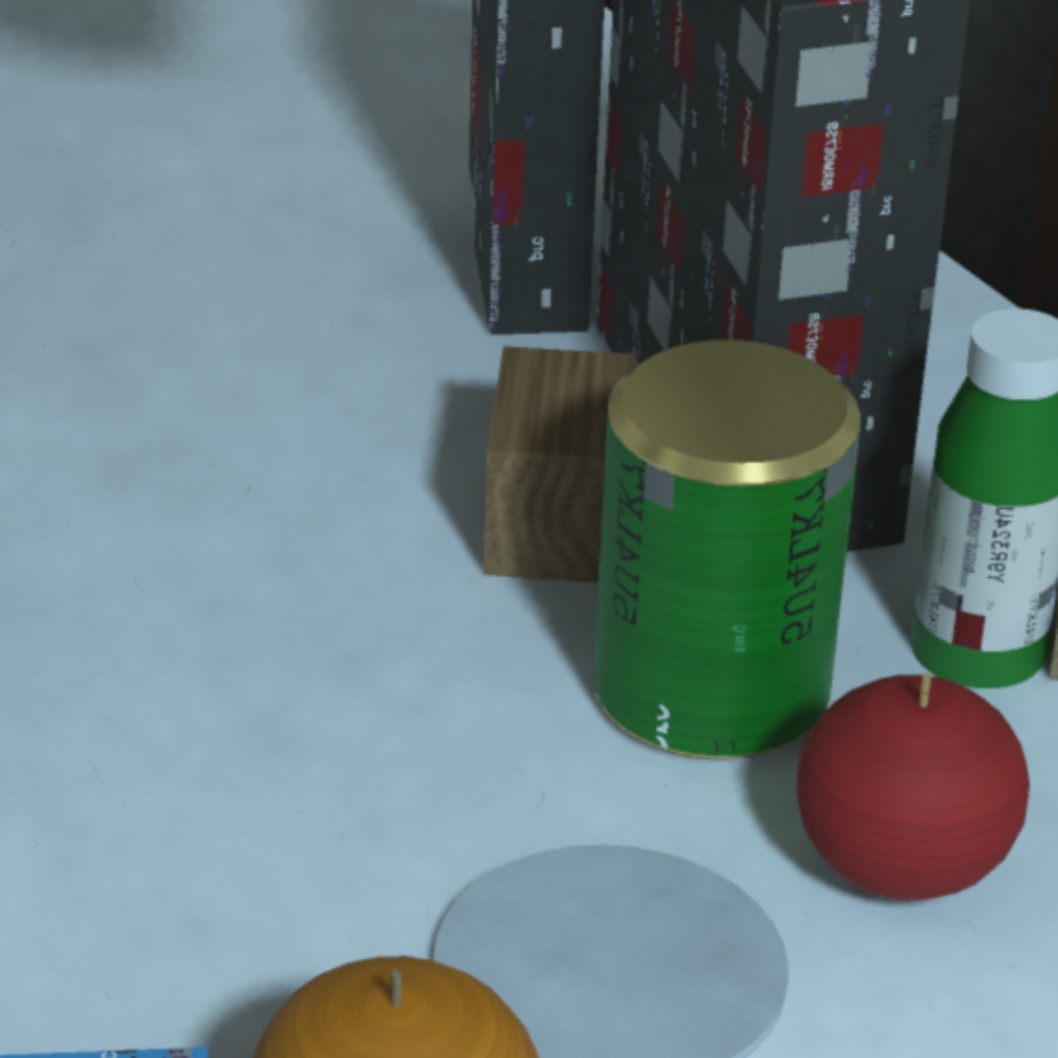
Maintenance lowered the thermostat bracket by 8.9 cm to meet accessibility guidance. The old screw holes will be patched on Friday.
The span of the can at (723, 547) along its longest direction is 12.6 cm.
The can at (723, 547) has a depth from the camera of 98.3 cm.
